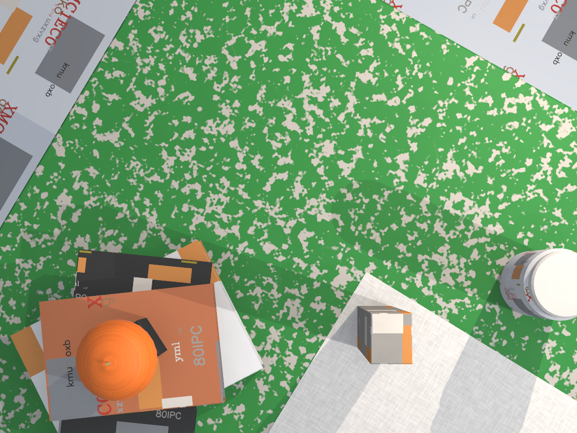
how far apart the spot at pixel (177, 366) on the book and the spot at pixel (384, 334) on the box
0.236 m
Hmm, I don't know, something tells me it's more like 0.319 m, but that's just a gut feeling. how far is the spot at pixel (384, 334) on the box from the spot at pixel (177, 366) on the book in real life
0.236 m
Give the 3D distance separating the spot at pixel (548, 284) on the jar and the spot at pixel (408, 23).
0.332 m
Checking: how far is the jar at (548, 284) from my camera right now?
0.885 m
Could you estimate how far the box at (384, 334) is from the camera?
0.828 m
